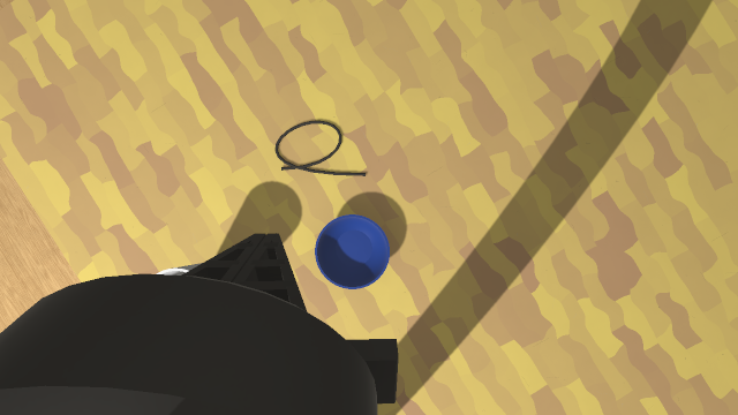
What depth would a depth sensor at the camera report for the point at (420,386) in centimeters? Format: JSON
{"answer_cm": 45}

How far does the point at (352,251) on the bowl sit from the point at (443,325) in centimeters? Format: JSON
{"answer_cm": 17}

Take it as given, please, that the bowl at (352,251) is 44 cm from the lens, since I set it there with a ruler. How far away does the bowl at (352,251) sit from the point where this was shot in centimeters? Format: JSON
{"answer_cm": 44}

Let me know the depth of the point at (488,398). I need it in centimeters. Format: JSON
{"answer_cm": 45}

